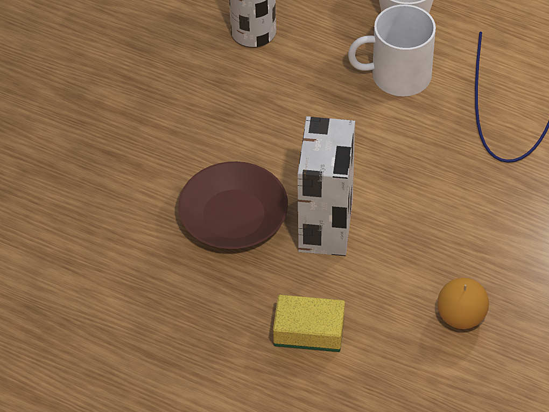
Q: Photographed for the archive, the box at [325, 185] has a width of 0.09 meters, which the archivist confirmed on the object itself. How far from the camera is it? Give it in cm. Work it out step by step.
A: Actual size ≈ 9.0 cm (given)
Edge pixels: (298, 185), (352, 187)
Size in pixels = sqrt((352 - 298)^2 + (187 - 185)^2) = 54 px
Focal length ≈ 1710 px
Distance from the camera = focal length * actual size / size in pixels = 1710 * 9.0 / 54 = 285.0 cm
